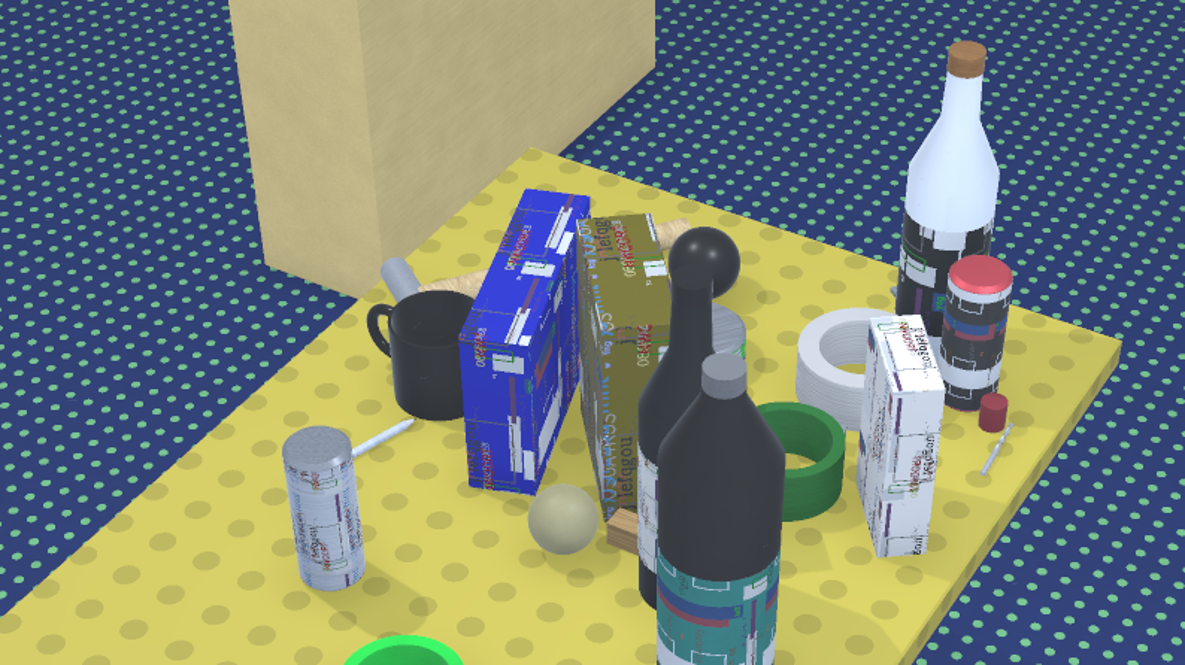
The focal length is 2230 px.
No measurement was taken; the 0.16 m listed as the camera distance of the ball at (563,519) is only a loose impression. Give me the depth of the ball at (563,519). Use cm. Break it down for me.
True size ≈ 5.4 cm
Opposite edges: (529, 519), (597, 519)
Size in pixels = 597 - 529 = 68 px
Depth = focal length · true size / size in pixels = 2230 · 5.4 / 68 = 177.1 cm
